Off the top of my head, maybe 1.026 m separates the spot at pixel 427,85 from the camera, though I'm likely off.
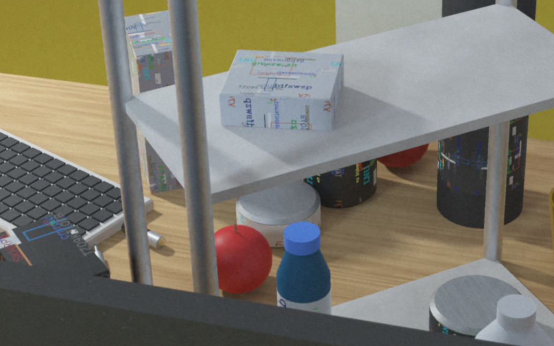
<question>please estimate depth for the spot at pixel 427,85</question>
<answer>1.074 m.</answer>
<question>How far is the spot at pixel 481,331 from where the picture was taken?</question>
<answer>1.098 m.</answer>
